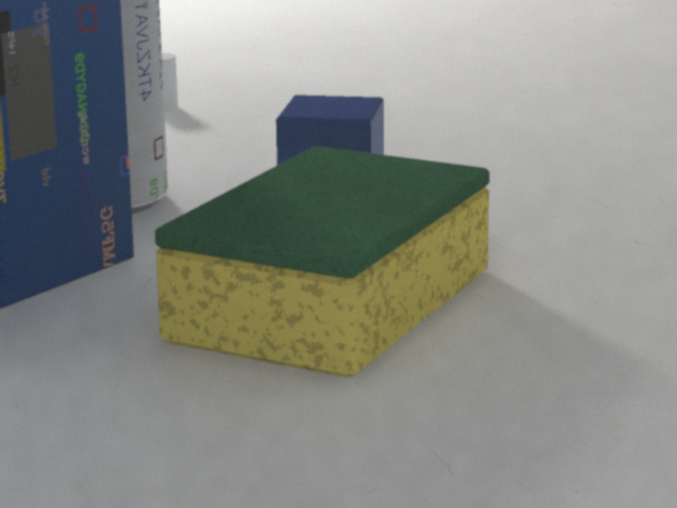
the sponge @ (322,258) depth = 49.9 centimetres
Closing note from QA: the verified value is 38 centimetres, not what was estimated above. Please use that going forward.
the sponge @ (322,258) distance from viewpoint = 38 centimetres
